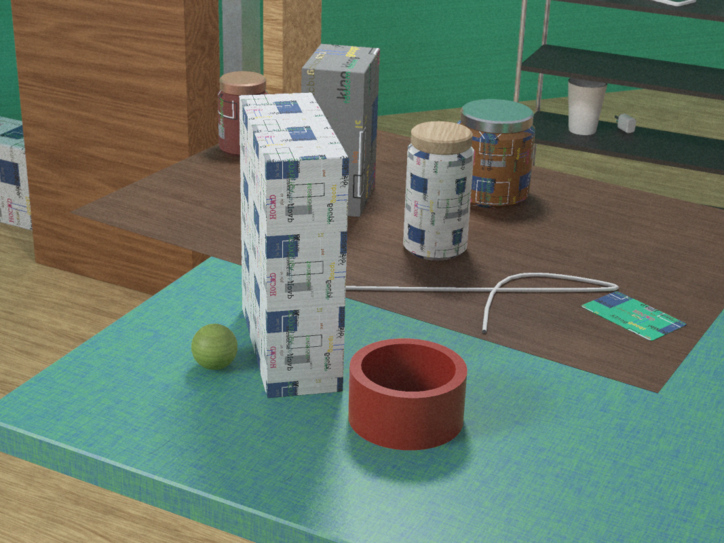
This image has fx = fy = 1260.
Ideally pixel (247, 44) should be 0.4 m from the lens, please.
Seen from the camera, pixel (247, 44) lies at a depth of 3.68 m.
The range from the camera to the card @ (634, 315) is 1.196 m.
